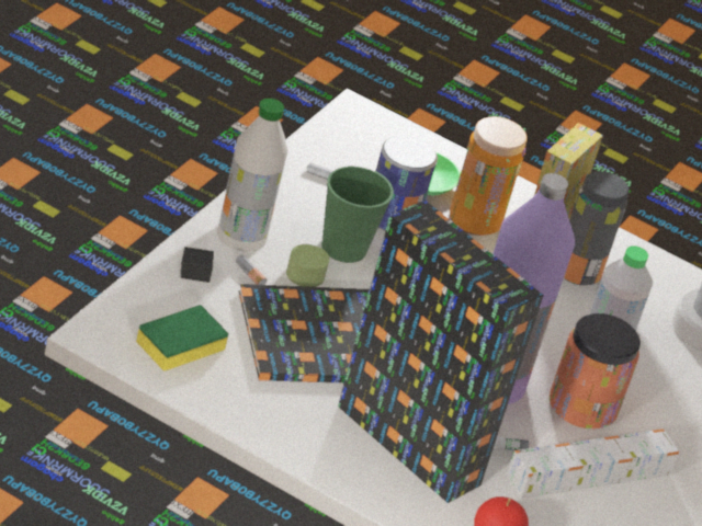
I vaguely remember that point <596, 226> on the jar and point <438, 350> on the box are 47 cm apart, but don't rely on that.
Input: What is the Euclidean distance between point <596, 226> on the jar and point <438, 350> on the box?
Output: about 46 cm
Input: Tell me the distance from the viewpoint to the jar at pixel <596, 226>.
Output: about 332 cm
